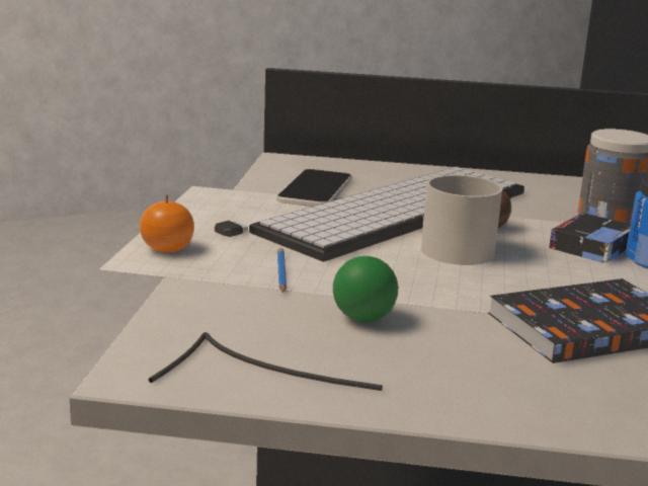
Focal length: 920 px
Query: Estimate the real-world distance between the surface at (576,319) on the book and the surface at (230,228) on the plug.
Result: 444mm
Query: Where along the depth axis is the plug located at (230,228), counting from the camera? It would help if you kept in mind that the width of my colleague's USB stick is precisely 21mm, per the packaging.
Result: 1140mm
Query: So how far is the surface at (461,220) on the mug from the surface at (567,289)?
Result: 154mm
